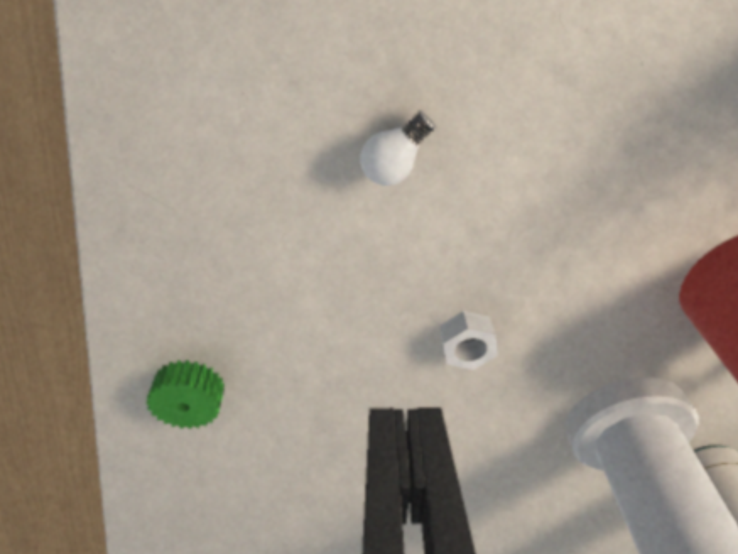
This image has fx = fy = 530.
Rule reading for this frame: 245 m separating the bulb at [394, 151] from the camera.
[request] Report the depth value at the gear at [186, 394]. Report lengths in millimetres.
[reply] 345 mm
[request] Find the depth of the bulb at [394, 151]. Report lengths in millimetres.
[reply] Roughly 245 mm. The 245 m figure must have the wrong number or unit.
